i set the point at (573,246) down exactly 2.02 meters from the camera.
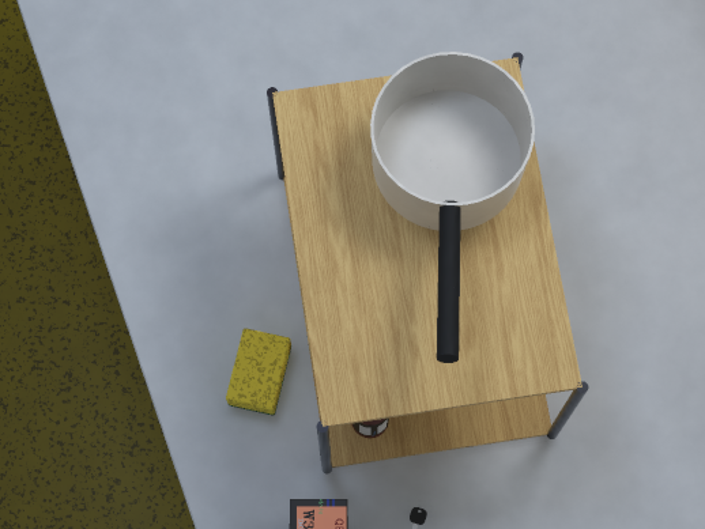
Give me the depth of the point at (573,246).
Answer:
2.02 meters from the camera.
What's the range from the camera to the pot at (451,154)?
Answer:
1.76 meters from the camera.
